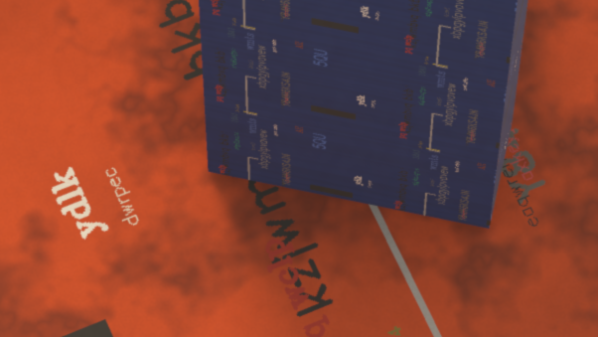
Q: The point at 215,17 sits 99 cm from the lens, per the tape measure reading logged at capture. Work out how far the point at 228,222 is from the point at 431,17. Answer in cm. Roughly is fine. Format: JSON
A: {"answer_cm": 15}
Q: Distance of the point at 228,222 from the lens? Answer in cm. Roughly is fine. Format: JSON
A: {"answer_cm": 108}
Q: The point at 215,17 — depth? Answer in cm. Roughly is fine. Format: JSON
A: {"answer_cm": 99}
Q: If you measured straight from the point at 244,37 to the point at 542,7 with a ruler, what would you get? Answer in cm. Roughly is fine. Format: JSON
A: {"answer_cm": 15}
